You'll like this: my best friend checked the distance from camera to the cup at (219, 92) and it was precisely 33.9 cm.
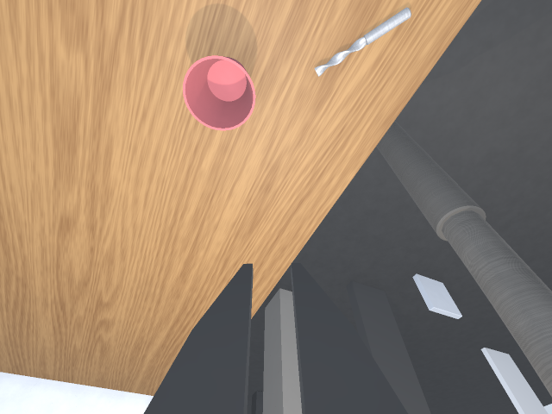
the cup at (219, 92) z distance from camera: 33.9 cm.
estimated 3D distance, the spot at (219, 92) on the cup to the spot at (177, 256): 30.1 cm.
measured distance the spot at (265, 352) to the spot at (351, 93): 147.2 cm.
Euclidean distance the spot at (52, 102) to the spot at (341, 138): 36.2 cm.
